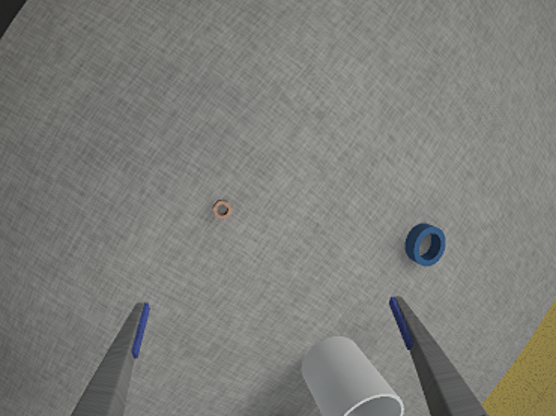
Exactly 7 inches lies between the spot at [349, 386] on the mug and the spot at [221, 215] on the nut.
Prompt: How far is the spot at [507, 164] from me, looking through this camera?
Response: 14.2 inches.

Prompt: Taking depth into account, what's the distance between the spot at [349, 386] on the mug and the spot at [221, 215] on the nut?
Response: 7 inches.

